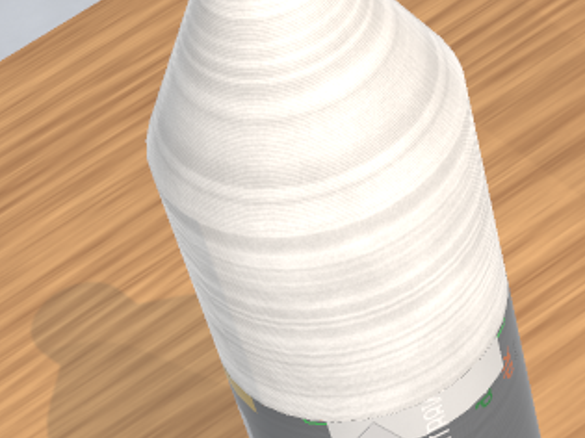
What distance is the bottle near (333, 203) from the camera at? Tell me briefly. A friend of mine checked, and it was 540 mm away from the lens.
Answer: The bottle near (333, 203) sits 540 mm from the camera.
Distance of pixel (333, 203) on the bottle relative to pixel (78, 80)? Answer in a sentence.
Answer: The Euclidean distance from pixel (333, 203) on the bottle to pixel (78, 80) measures 450 mm.
